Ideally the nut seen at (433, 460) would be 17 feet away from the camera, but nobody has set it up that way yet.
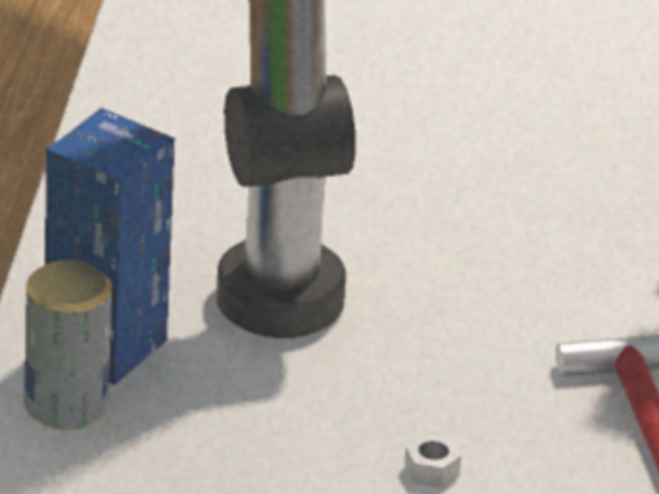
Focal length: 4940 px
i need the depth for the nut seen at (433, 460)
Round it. About 13 feet
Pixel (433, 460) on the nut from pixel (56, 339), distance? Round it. About 1 foot
